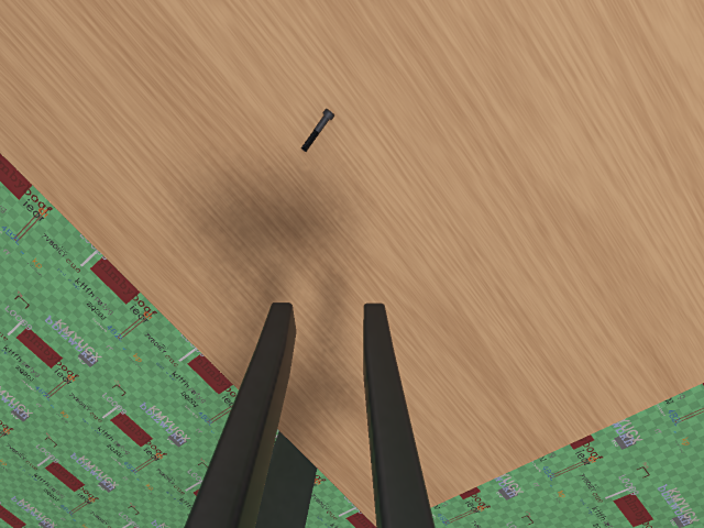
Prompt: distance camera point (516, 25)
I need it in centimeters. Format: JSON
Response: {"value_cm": 20}

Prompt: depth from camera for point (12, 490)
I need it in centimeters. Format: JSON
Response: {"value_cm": 143.8}

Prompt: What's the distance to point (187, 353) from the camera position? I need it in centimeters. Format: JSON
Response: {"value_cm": 115.9}

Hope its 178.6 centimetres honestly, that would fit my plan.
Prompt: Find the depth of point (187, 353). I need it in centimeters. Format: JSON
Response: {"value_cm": 115.9}

